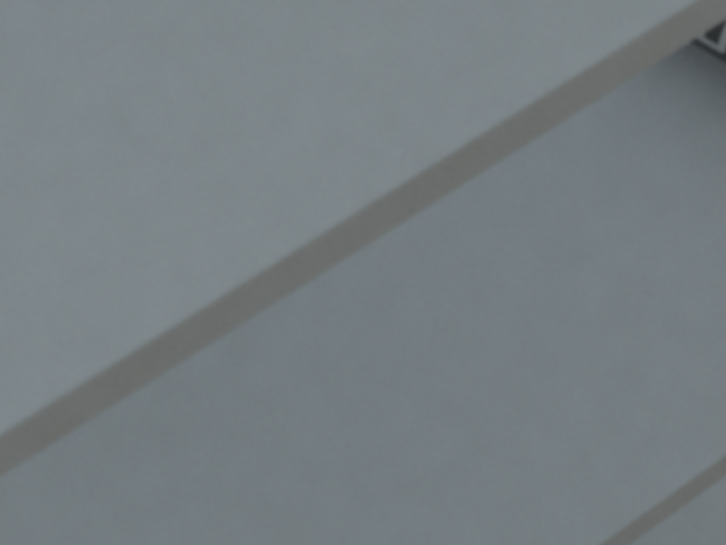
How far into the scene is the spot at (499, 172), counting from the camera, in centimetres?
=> 64 centimetres
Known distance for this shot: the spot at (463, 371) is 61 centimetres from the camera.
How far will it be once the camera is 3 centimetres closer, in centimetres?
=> 58 centimetres
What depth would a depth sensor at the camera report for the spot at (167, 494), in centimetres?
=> 59 centimetres
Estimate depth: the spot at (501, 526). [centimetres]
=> 59 centimetres
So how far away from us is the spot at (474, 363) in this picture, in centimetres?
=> 61 centimetres
